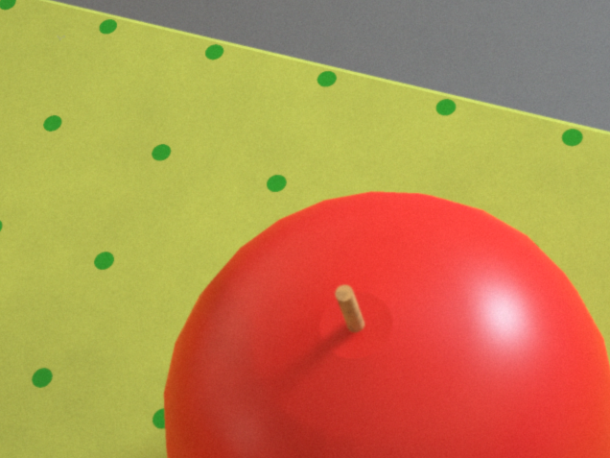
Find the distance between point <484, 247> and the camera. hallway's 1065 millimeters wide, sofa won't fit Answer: Maybe 208 millimeters.
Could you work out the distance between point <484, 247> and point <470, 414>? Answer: I get 28 millimeters.
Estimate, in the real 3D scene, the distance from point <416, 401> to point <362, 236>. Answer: It's about 29 millimeters.
